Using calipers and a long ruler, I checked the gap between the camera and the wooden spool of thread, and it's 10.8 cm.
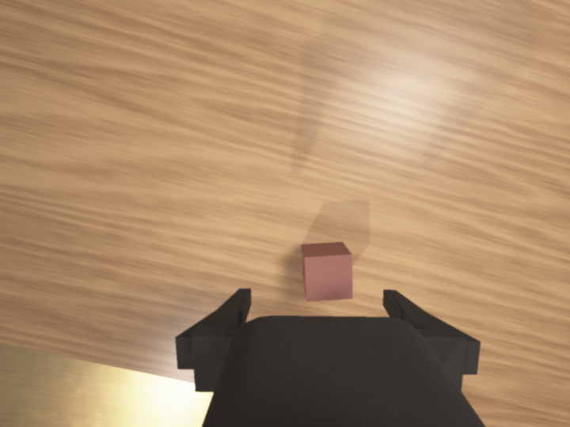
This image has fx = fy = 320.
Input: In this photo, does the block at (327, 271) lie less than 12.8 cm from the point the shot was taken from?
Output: No.
